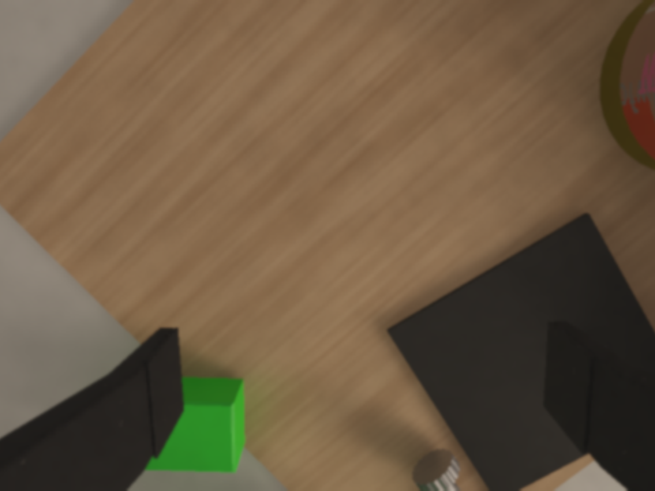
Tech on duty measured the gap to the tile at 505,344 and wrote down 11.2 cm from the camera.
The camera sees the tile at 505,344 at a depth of 11.2 cm.
